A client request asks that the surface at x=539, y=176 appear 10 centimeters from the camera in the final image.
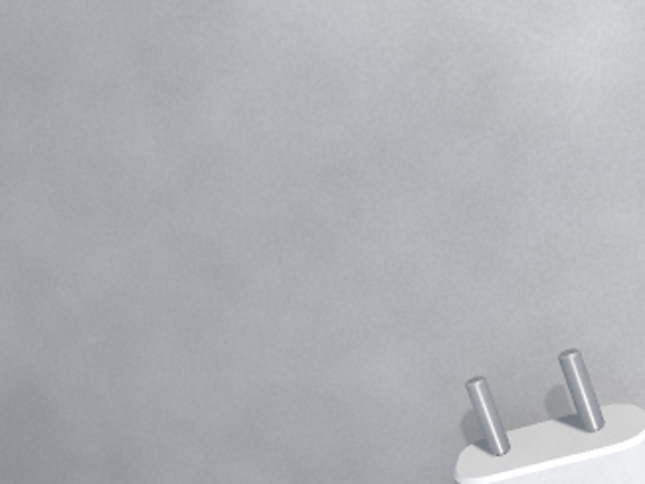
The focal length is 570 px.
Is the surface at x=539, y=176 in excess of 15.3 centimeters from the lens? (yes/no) no
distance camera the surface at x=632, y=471 9.2 centimeters
